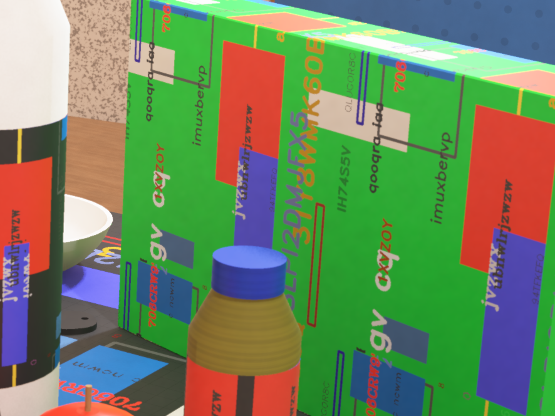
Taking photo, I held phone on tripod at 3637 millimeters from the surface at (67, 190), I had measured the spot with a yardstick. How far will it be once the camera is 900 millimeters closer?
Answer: 2737 millimeters
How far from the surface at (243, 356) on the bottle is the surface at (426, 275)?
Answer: roughly 101 millimeters
